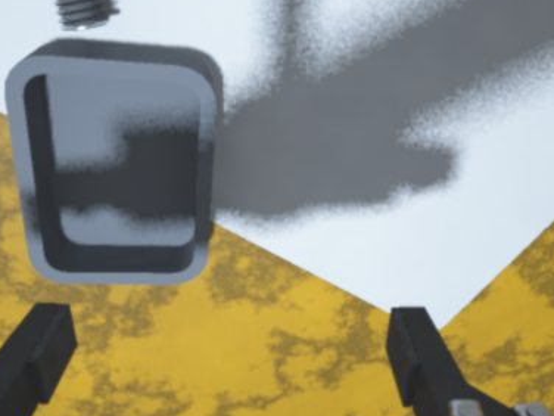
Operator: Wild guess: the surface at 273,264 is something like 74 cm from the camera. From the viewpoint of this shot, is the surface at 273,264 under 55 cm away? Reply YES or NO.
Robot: YES.
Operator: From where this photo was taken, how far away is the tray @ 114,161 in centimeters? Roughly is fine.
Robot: Somewhere near 20 cm.
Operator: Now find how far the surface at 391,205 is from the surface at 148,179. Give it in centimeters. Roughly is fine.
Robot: The distance is about 11 cm.
